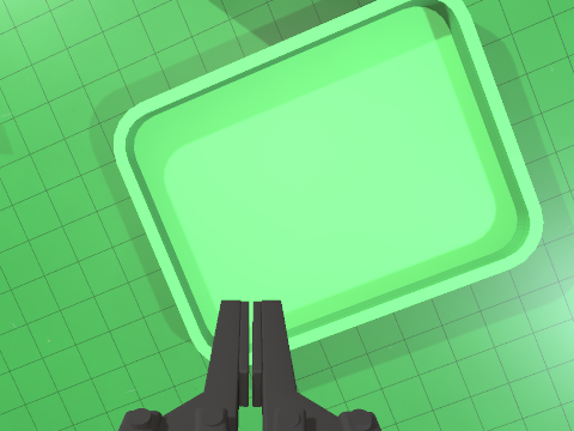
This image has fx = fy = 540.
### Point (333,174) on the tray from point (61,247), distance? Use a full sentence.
Measured in 3D, the distance from point (333,174) on the tray to point (61,247) is 15.5 centimeters.

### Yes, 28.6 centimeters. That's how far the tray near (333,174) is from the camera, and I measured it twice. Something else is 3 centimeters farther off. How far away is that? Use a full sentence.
Going by the figure you gave, it's 31.6 centimeters.

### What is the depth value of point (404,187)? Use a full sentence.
The camera sees point (404,187) at a depth of 28.6 centimeters.

